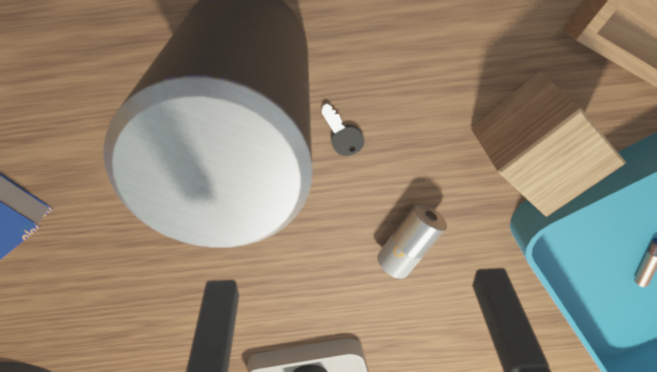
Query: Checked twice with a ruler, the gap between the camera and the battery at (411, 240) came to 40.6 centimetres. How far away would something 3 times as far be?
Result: 121.8 centimetres.
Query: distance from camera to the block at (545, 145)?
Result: 31.1 centimetres.
